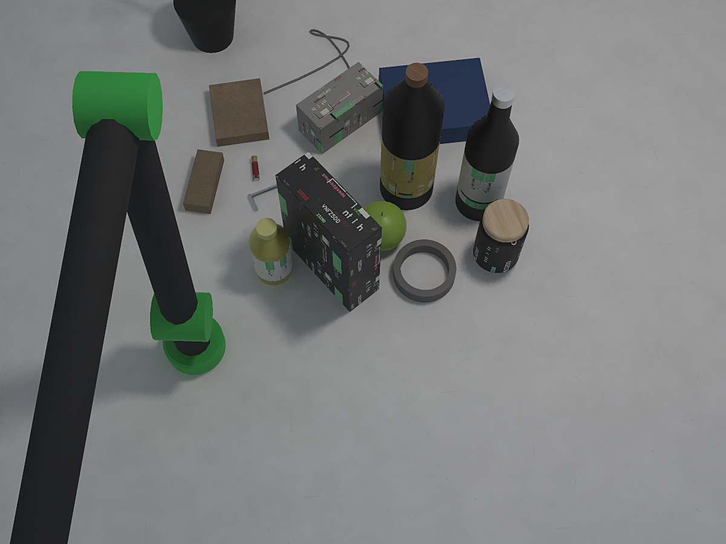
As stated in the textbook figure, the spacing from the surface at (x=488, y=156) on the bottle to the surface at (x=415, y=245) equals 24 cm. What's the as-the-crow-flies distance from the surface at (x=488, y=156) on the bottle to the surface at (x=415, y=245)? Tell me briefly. According to the information above, 24 cm.
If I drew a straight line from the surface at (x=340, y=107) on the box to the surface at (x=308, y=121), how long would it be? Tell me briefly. Straight line: 6.5 cm.
